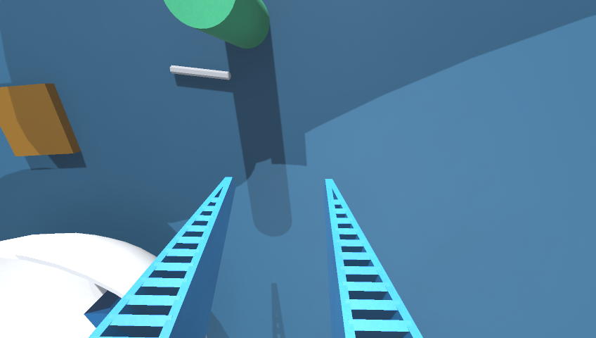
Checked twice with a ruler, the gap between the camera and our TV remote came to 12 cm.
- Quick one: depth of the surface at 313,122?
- around 15.5 cm
